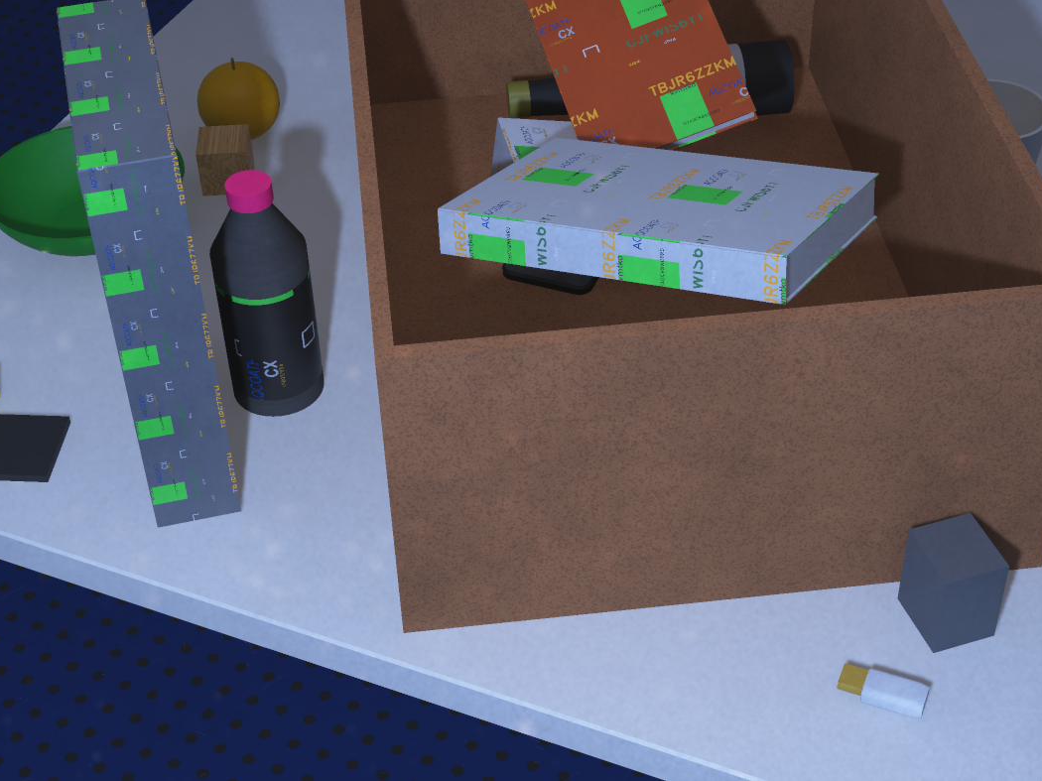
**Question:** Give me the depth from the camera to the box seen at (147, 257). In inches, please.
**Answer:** 41.7in

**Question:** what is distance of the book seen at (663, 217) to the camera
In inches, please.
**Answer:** 42.6in

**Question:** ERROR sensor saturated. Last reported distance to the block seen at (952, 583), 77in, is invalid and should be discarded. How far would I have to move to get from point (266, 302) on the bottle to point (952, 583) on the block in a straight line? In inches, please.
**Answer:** 18.6in

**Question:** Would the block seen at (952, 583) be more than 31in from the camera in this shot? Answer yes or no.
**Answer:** Yes

